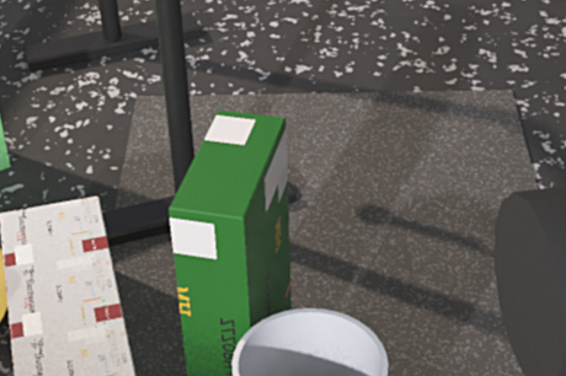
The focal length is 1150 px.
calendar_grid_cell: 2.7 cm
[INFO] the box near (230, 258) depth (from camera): 59.2 cm
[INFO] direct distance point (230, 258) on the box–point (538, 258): 17 cm
